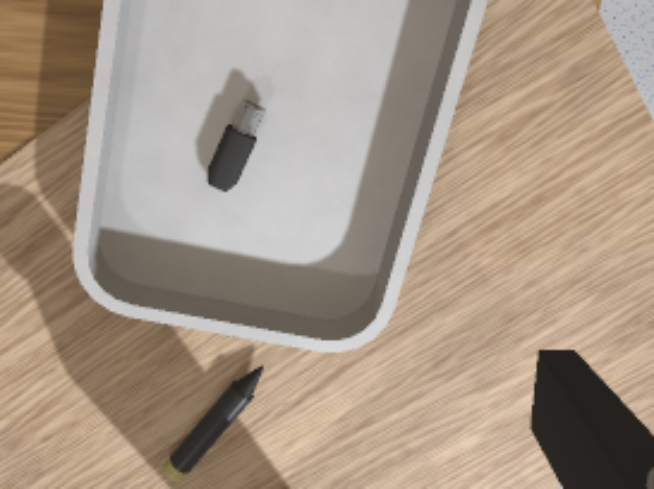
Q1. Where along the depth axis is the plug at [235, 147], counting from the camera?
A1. About 35.1cm

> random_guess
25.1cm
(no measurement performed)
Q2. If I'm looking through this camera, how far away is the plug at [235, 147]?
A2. About 35.1cm

